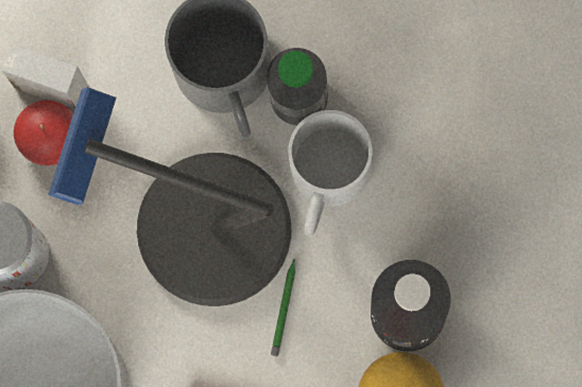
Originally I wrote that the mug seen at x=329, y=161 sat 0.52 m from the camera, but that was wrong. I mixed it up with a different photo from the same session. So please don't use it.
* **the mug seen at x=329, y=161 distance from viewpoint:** 2.24 m
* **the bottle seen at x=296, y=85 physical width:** 0.05 m
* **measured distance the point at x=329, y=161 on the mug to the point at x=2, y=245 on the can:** 0.32 m
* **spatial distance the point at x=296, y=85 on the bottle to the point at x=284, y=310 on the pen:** 0.22 m
